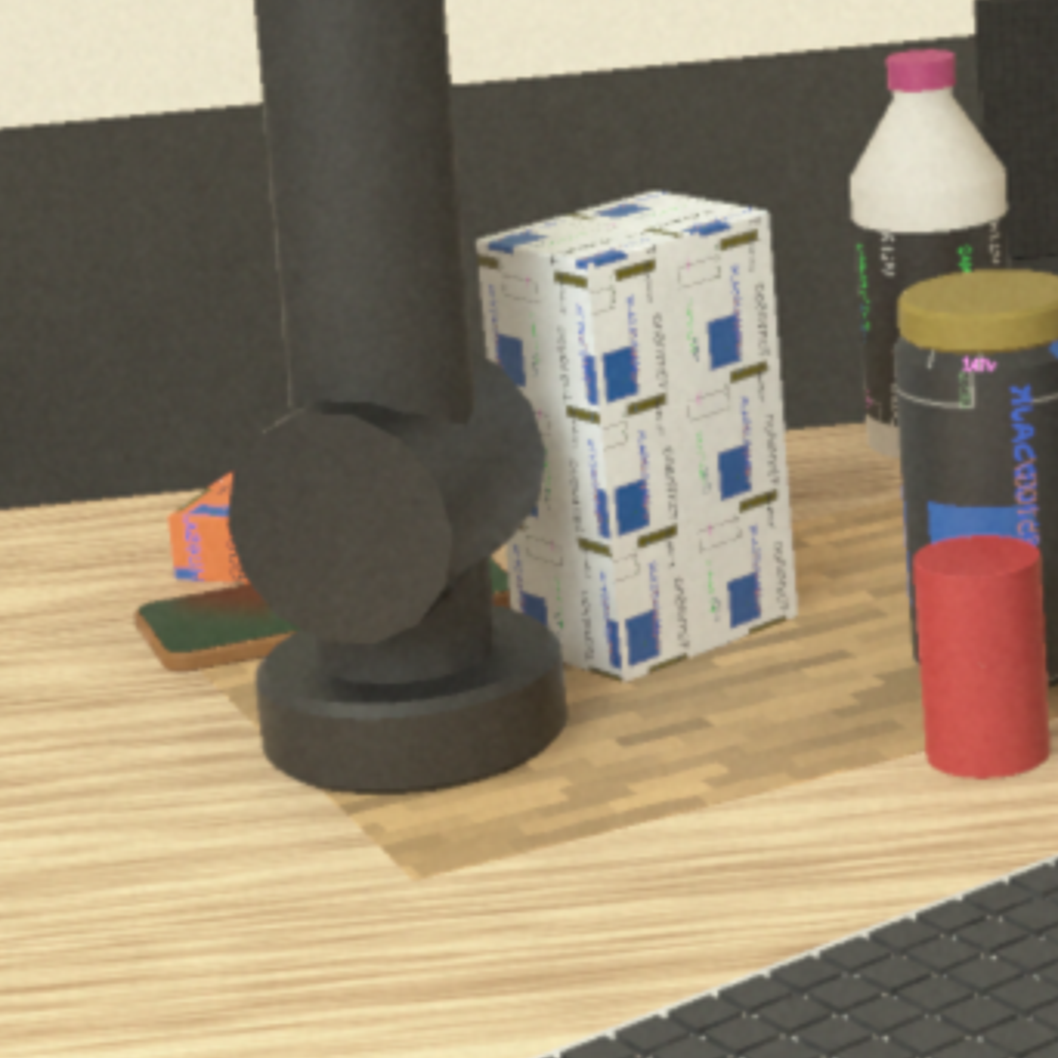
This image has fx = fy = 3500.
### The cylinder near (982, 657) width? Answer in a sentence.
I'd put it at 0.04 m.

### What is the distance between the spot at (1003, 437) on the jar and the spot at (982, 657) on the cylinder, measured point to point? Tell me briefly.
roughly 0.09 m

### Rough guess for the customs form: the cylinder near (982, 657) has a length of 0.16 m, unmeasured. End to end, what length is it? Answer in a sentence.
I'd put the cylinder near (982, 657) at 0.08 m.

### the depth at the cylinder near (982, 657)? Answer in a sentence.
It's roughly 1.21 m from the lens.

